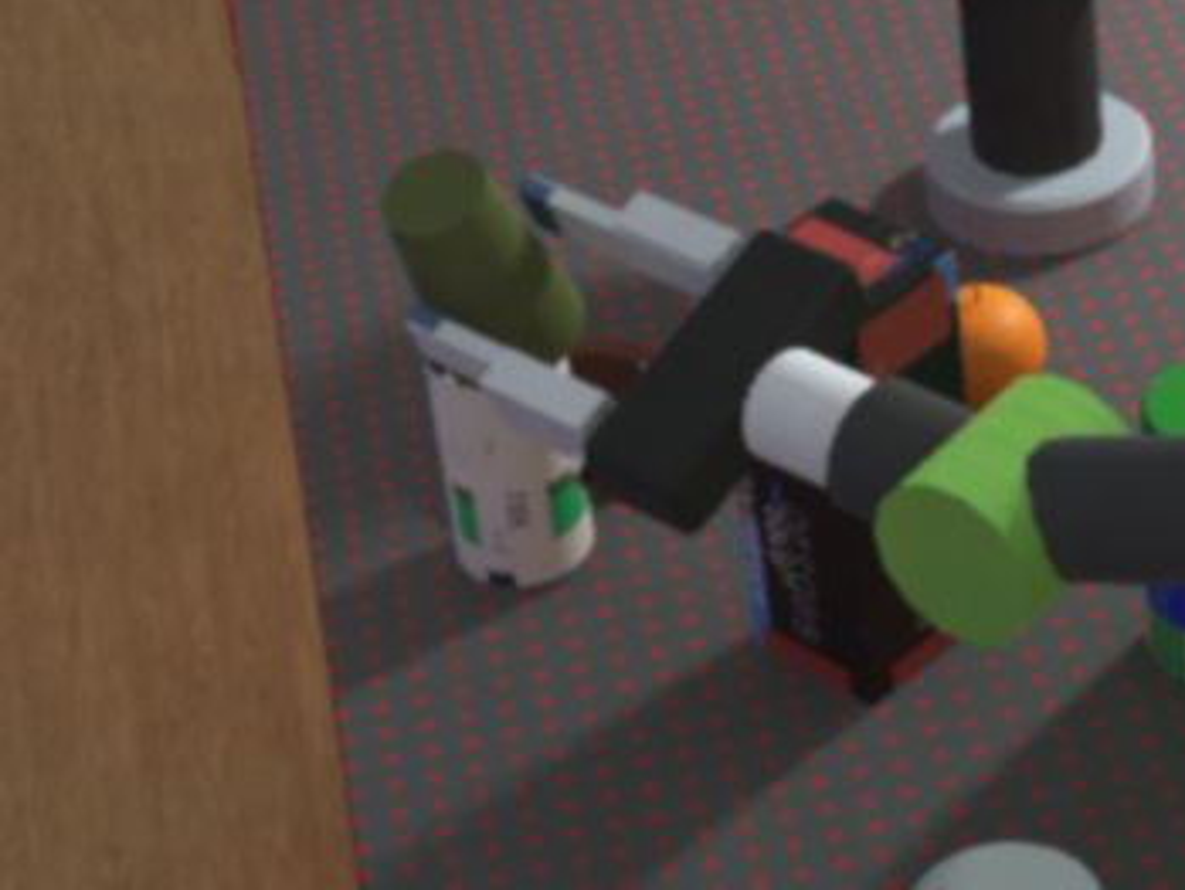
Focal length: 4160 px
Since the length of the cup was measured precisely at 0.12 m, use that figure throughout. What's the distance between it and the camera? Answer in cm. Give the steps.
Actual size = 12.0 cm (from the question)
Edge pixels: (402, 171), (551, 365)
Size in pixels = √((551 - 402)² + (365 - 171)²) = 245 px
Depth = focal length · actual size / size in pixels = 4160 · 12.0 / 245 = 203.8 cm
